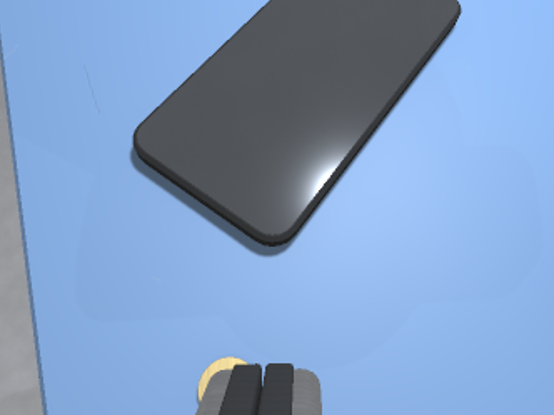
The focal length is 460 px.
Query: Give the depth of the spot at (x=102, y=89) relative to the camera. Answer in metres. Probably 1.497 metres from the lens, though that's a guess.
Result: approx. 0.184 metres
